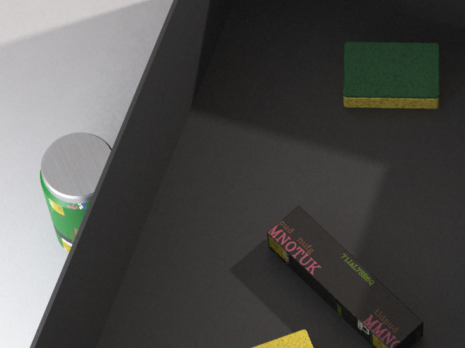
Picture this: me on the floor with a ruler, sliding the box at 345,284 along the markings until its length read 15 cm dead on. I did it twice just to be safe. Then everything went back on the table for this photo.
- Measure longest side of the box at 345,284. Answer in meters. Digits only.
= 0.15
